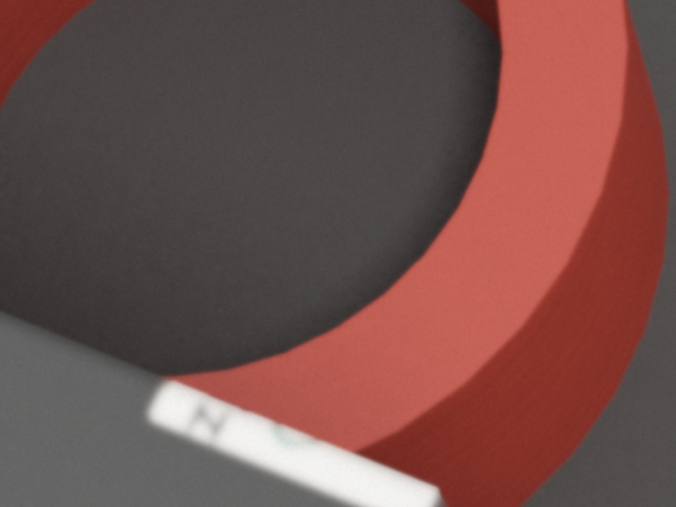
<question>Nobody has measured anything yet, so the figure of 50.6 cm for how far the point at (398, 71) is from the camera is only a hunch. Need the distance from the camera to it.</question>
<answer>56.7 cm or so.</answer>
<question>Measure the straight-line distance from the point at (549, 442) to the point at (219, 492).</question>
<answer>I'd say 28.6 cm.</answer>
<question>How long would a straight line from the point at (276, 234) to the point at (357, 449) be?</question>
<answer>Somewhere around 6.8 cm.</answer>
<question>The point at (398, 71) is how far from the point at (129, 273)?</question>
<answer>Somewhere around 4.3 cm.</answer>
